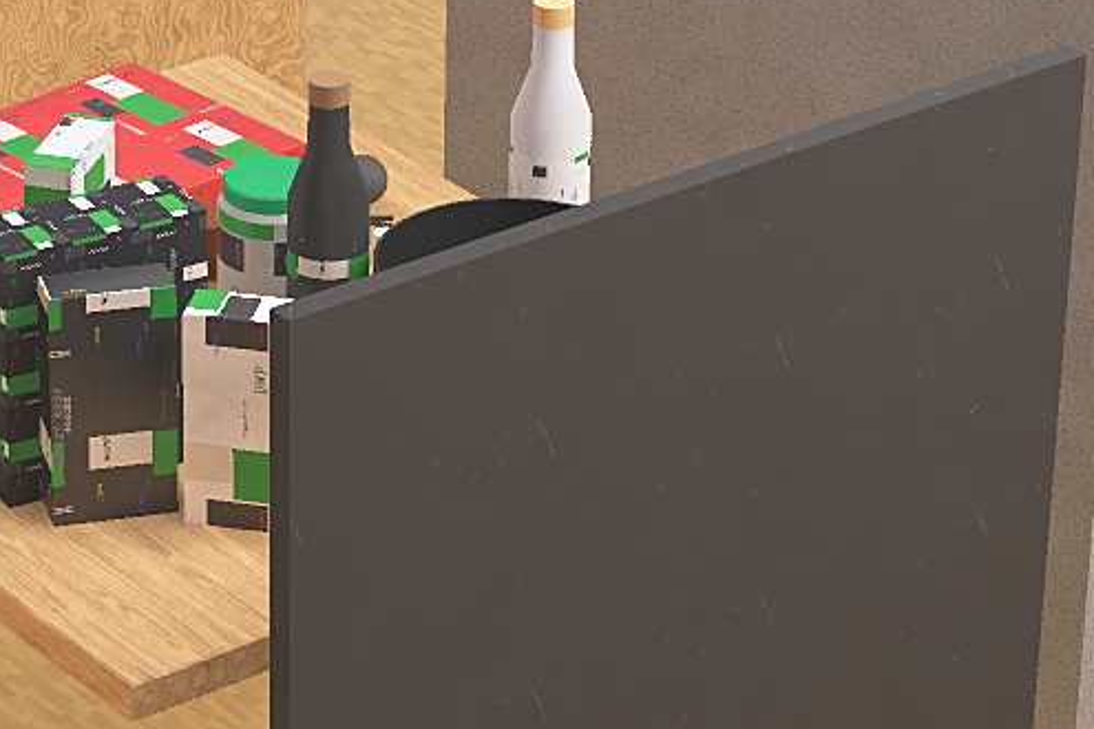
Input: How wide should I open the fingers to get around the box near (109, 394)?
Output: 0.09m.
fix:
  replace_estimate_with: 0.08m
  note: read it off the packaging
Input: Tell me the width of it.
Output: 0.08m.
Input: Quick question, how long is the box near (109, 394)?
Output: 0.15m.
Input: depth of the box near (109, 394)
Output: 2.88m.
